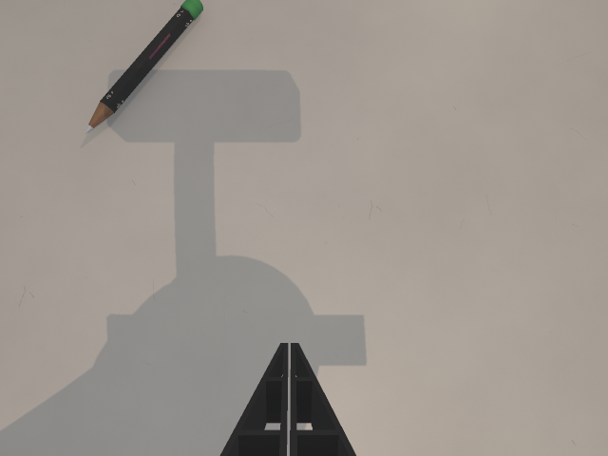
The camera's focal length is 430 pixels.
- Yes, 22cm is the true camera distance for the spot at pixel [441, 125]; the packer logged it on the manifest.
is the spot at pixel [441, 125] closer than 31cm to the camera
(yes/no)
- yes
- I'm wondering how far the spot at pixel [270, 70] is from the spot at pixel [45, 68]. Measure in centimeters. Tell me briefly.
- The spot at pixel [45, 68] and the spot at pixel [270, 70] are 11cm apart.
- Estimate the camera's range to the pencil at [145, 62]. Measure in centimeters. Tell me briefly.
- Seen from the camera, the pencil at [145, 62] lies at a depth of 21cm.
